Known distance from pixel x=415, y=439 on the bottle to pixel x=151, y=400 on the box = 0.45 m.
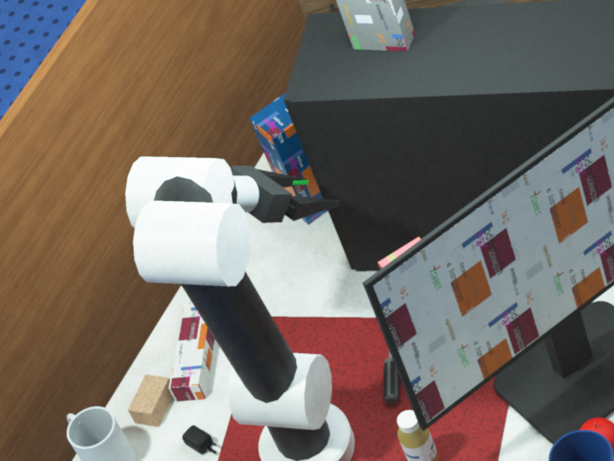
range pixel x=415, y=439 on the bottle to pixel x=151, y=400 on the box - 0.45 m.
